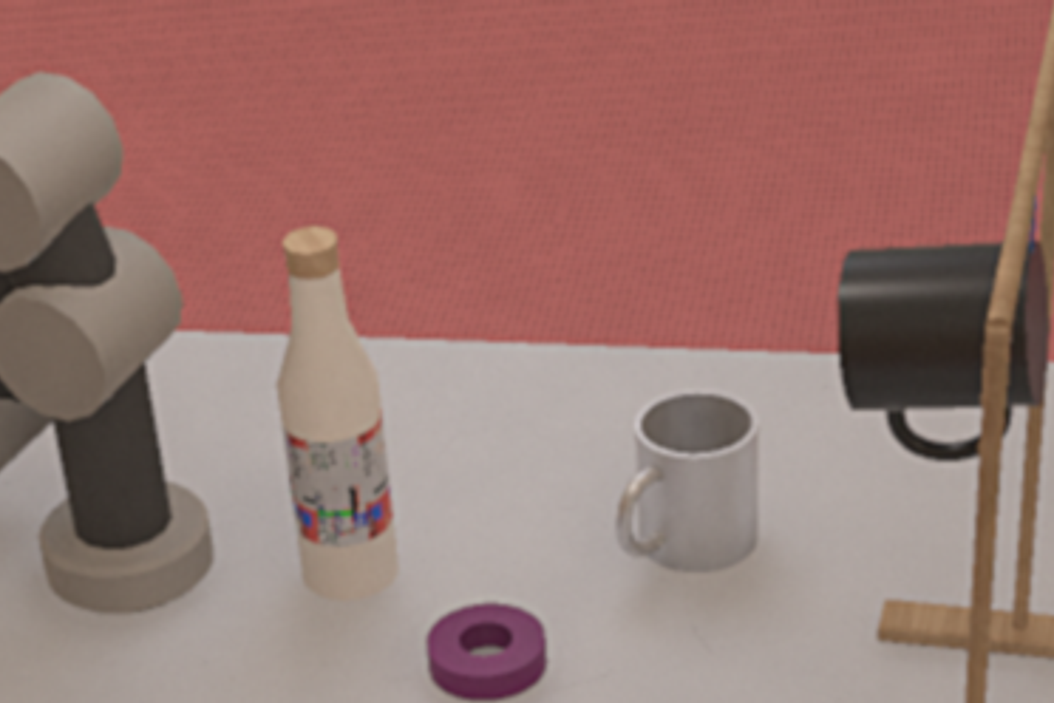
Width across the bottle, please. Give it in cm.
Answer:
around 6 cm
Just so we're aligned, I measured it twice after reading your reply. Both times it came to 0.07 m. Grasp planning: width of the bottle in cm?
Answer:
7 cm
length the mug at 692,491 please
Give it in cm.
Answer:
around 13 cm
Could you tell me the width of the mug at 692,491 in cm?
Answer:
around 9 cm
